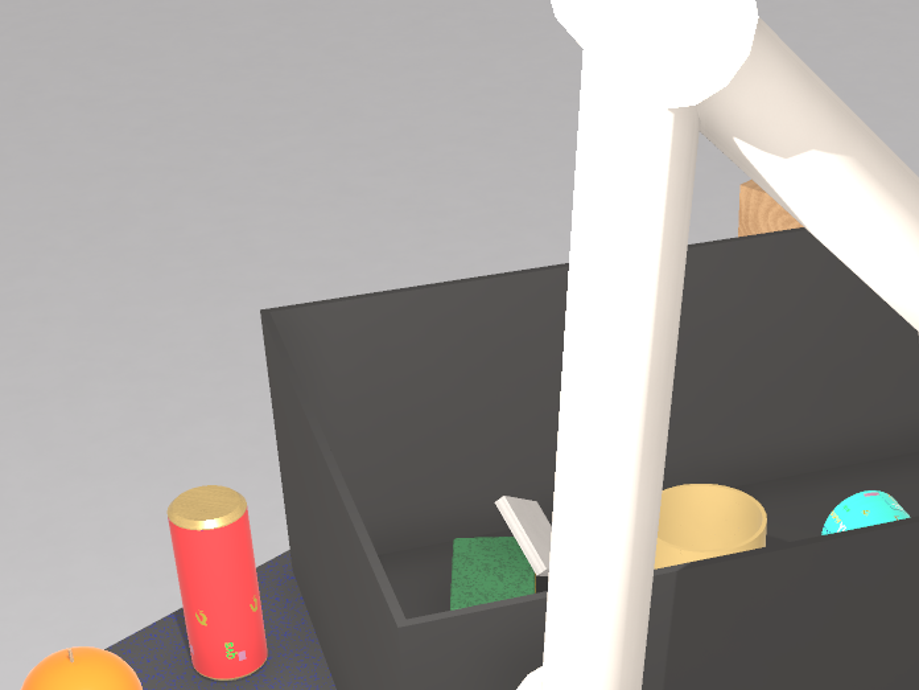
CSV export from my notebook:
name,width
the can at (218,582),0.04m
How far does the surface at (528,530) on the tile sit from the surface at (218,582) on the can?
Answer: About 0.18m
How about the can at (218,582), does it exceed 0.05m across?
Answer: No
